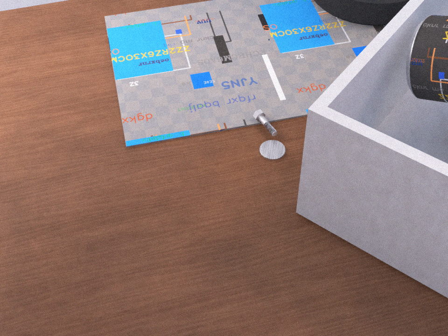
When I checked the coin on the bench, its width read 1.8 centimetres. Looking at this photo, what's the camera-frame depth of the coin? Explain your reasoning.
Real span ≈ 1.8 cm, as given
Edge pixels: (259, 150), (285, 150)
Span in pixels = 285 - 259 = 26 px
Focal length ≈ 620 px
Depth = focal length × real span / span in pixels = 620 × 1.8 / 26 = 42.9 cm
